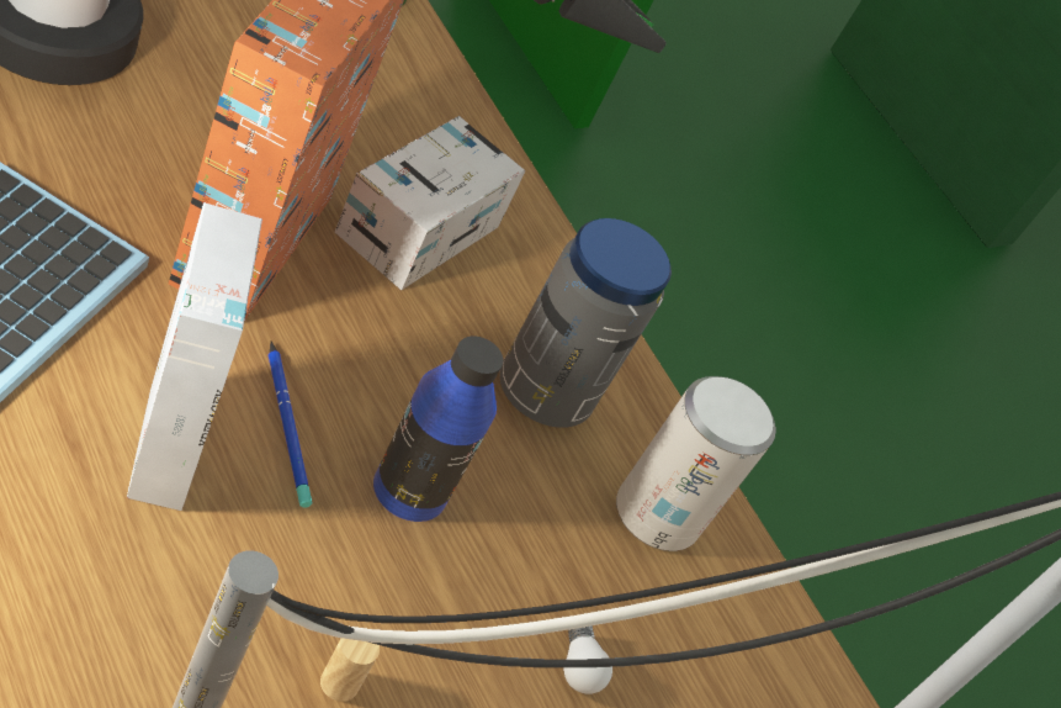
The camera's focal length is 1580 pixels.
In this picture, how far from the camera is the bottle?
Approx. 994 mm.
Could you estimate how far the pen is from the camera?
Approx. 1070 mm.
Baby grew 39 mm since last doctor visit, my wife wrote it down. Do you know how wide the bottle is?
Approx. 52 mm.
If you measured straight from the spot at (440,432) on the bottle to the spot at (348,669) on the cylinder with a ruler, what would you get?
Approx. 163 mm.
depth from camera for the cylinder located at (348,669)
Approx. 935 mm.
